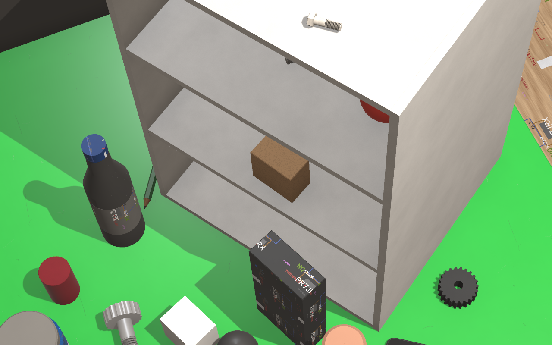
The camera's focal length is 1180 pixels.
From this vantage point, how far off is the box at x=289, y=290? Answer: 137.6 centimetres
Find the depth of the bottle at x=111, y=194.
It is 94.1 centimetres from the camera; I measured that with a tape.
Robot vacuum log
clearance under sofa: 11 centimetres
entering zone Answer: 94.1 centimetres
